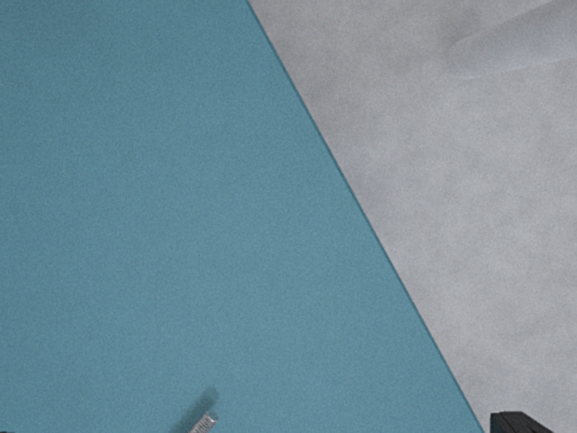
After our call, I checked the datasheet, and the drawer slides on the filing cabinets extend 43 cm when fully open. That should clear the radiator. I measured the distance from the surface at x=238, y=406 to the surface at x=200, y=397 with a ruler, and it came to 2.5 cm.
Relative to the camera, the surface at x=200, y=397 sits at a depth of 32.8 cm.
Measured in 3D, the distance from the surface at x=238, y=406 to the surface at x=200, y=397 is 2.5 cm.
